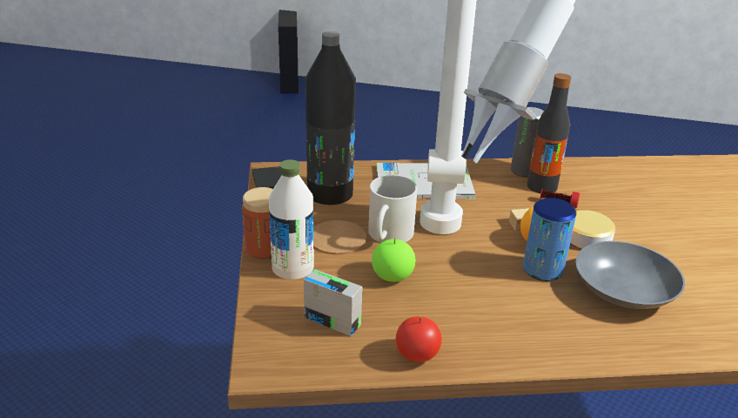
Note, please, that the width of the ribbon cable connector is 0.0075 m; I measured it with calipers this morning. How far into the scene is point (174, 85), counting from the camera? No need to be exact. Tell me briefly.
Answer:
4.18 m, roughly.
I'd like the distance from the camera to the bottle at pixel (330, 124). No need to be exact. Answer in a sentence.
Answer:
I'd estimate 1.22 m.
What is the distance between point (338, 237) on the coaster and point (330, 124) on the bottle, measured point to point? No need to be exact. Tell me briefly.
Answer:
Roughly 0.2 m.
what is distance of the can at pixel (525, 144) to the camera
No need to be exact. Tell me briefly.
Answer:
1.39 m or so.
